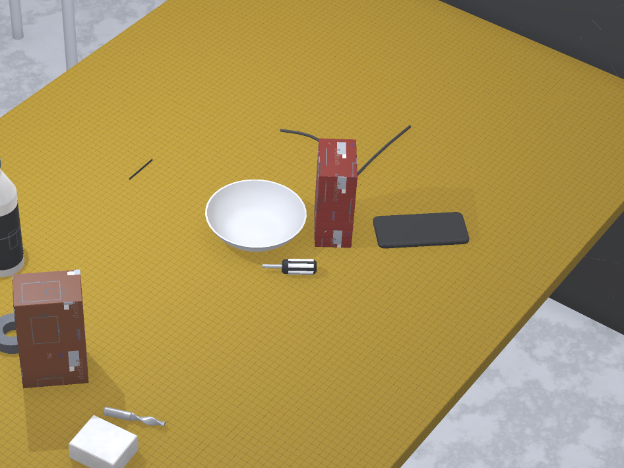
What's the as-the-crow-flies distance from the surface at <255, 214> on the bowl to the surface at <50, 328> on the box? Close to 0.5 m.
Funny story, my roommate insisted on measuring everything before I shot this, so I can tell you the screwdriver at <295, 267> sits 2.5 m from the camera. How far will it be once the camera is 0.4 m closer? That comes to 2.1 m.
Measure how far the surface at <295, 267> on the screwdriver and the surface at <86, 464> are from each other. Straight line: 0.5 m.
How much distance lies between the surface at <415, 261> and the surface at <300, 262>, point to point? 0.2 m
